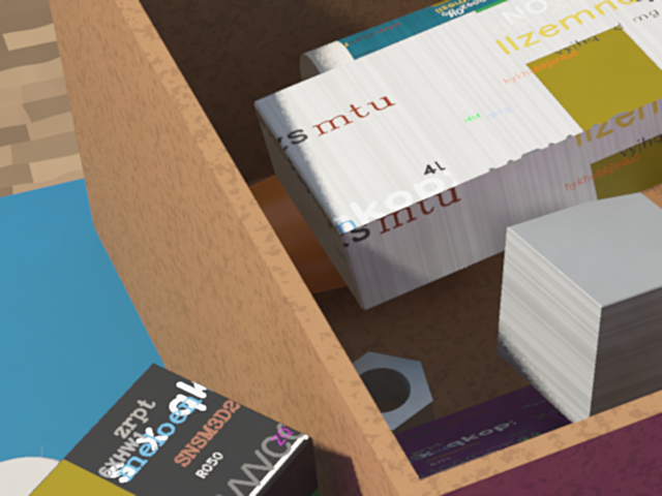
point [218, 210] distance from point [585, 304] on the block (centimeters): 12.7
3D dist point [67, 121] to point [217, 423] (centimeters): 140.1
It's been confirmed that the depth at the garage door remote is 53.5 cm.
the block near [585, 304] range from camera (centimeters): 81.7
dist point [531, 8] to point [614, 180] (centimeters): 8.5
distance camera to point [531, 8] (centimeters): 90.9
